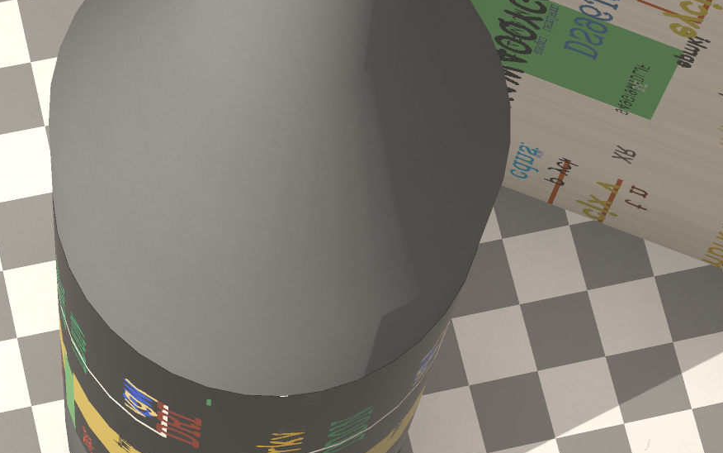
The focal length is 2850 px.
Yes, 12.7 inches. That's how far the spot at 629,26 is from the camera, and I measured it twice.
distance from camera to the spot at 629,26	12.7 inches
